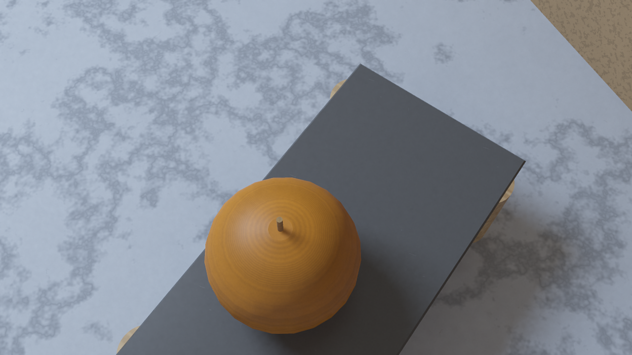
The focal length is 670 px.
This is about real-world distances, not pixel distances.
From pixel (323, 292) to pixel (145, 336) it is 9.8 cm.
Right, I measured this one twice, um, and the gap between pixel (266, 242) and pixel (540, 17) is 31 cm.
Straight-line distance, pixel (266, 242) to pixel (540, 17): 31 cm.
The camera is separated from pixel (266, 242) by 27.1 cm.
